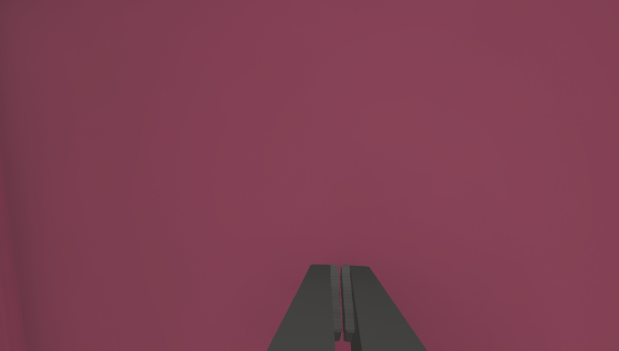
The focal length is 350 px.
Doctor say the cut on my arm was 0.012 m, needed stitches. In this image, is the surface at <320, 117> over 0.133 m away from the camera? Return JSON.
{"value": false}
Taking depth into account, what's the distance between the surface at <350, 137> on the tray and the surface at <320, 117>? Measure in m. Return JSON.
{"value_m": 0.011}
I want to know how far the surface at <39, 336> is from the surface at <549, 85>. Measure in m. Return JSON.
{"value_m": 0.19}
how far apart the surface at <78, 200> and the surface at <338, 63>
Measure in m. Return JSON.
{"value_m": 0.108}
